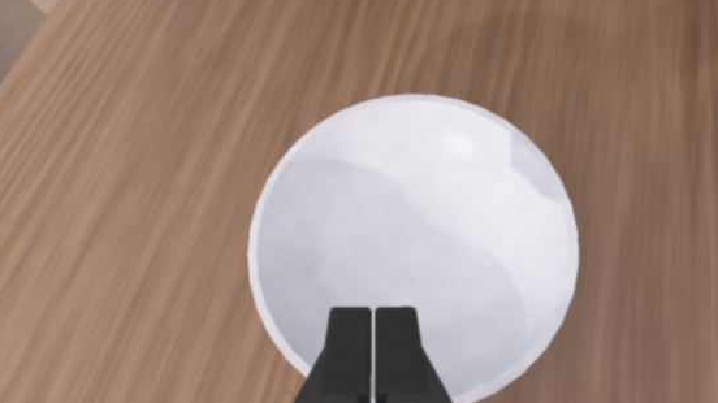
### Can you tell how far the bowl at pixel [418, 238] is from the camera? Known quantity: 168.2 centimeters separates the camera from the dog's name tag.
15.5 centimeters.

